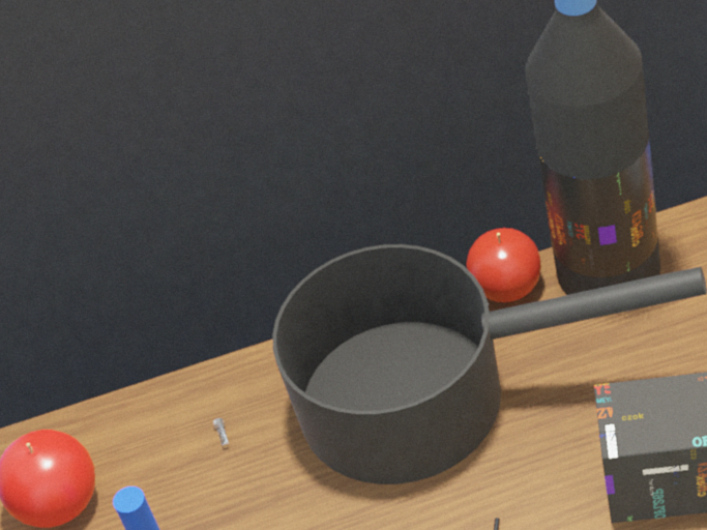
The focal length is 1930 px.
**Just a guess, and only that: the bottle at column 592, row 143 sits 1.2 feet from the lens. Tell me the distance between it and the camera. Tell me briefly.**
Depth: 4.7 feet.

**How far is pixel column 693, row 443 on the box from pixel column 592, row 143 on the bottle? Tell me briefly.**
Estimated: 0.8 feet.

